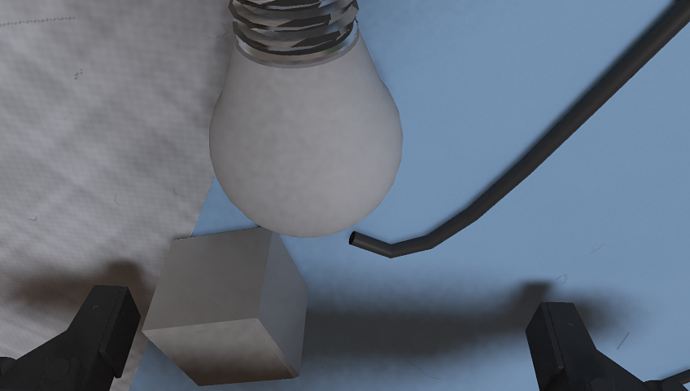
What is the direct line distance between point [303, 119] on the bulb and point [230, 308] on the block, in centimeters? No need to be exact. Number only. 6
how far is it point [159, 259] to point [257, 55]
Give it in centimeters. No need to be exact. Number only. 9
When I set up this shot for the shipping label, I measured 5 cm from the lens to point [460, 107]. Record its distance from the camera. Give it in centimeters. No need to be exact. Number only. 5
